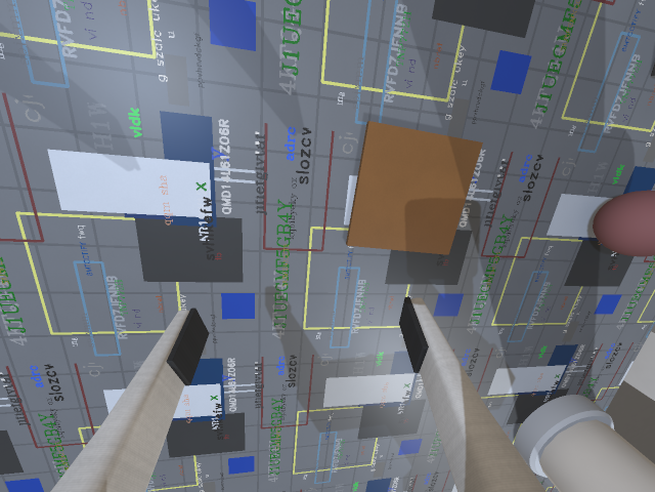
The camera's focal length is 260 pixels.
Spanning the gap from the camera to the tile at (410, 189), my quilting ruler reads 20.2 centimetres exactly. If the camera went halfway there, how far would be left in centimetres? 10.1 centimetres
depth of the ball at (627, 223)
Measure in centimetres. 20.7 centimetres
